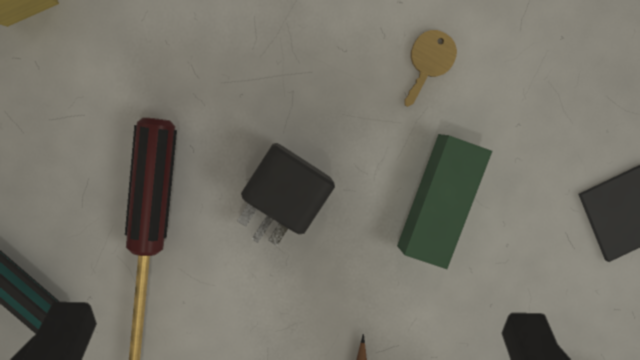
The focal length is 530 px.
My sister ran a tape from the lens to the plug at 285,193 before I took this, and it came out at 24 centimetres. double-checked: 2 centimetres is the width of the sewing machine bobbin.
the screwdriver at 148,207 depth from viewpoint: 25 centimetres
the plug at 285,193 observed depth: 24 centimetres
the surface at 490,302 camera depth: 29 centimetres
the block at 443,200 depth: 26 centimetres
